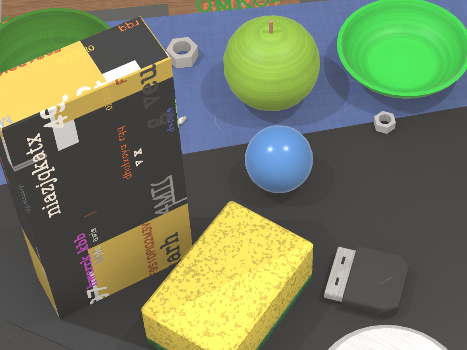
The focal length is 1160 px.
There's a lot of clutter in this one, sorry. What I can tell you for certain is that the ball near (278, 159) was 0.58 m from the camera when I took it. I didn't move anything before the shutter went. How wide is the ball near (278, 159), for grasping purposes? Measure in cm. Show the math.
Distance ≈ 58.0 cm (given)
Endpoints: (255, 183), (302, 135)
Apparent span = √((302 - 255)² + (183 - 135)²) = 67 px
Physical span = distance × apparent span / focal length = 58.0 × 67 / 1160 = 3.4 cm
